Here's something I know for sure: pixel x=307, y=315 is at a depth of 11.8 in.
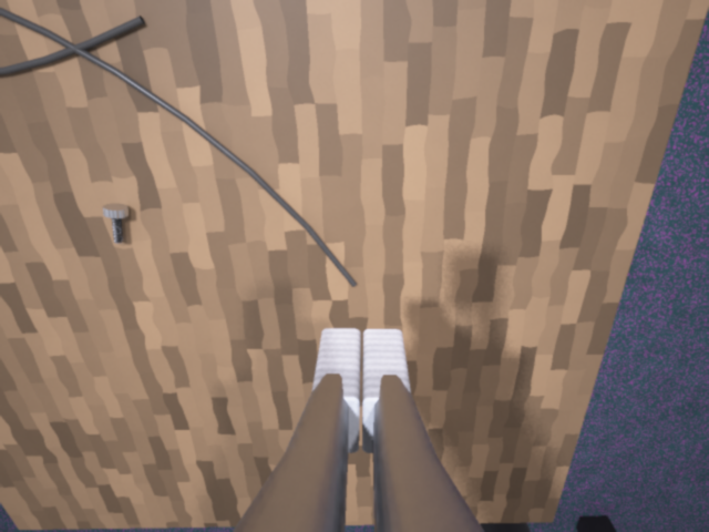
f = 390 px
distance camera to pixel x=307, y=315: 11.8 in
